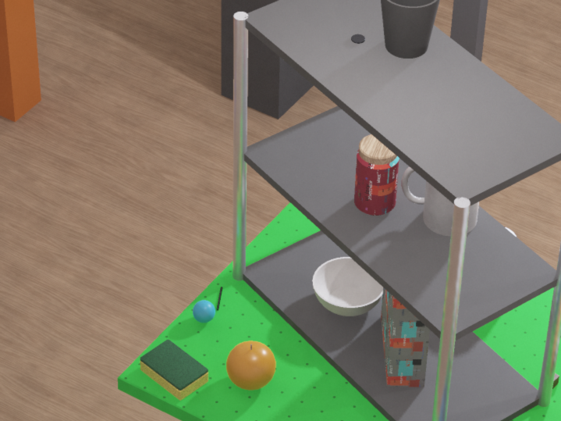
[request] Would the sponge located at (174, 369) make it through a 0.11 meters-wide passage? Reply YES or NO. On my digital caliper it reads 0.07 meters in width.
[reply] YES
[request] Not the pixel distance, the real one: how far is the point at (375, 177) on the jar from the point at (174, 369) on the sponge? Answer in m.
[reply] 0.48 meters
